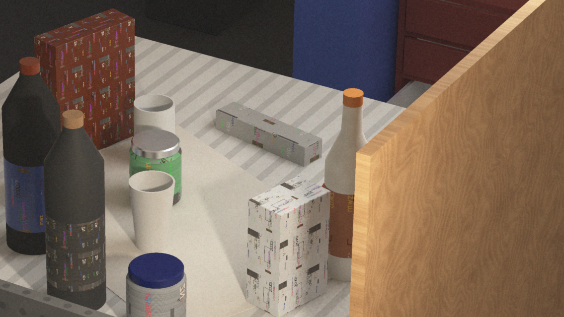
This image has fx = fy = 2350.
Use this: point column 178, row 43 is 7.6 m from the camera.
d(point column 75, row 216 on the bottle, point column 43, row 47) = 0.59 m
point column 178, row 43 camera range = 7.6 m
